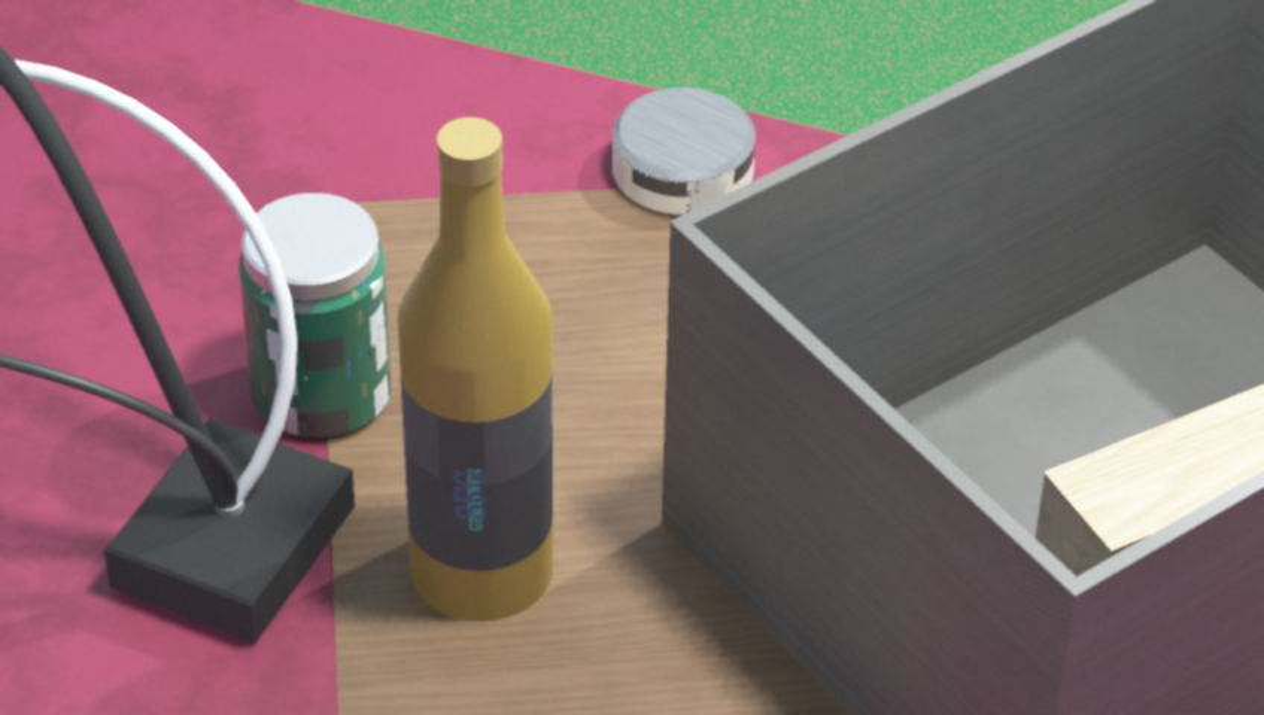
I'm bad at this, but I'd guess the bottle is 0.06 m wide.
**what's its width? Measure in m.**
I'd put it at 0.08 m.

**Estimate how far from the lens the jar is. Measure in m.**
Close to 1.73 m.

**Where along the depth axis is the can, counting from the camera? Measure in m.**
It's 1.92 m away.

